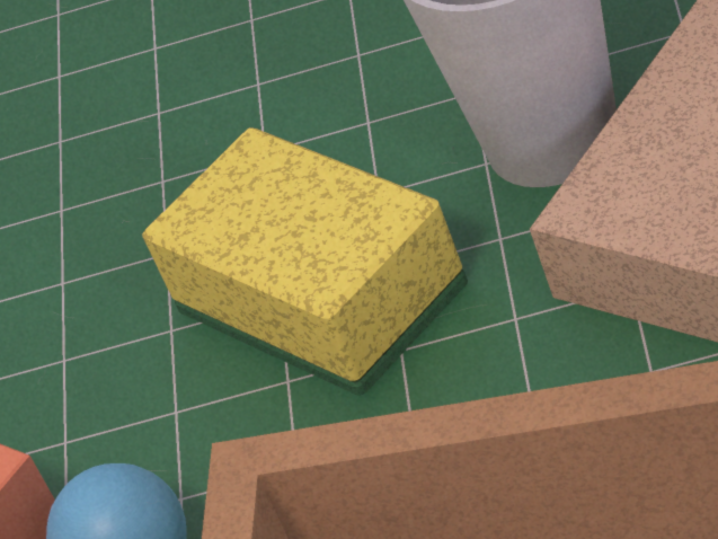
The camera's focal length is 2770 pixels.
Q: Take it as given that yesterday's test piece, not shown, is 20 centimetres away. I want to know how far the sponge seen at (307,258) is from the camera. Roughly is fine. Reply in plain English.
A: In camera coordinates, the sponge seen at (307,258) has a depth of 88 centimetres.
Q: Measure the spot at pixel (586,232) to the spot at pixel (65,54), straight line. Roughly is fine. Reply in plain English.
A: Straight-line distance, the spot at pixel (586,232) to the spot at pixel (65,54): 28 centimetres.
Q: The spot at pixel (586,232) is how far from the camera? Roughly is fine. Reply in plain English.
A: Measured from the camera, the spot at pixel (586,232) is 86 centimetres away.
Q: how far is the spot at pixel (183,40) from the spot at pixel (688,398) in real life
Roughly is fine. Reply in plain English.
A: Taking depth into account, the spot at pixel (688,398) and the spot at pixel (183,40) are 47 centimetres apart.
